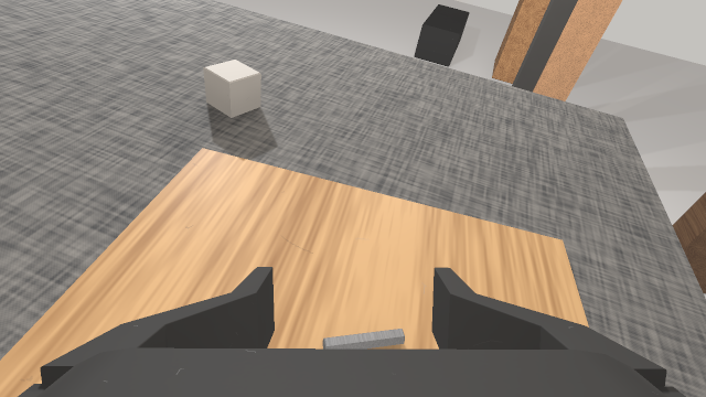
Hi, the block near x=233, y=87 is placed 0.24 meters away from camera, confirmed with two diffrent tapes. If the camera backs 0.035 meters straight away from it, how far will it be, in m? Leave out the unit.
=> 0.275
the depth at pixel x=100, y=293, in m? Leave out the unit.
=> 0.146
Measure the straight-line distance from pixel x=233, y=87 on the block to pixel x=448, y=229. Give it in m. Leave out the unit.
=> 0.155
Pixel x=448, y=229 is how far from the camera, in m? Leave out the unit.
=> 0.204
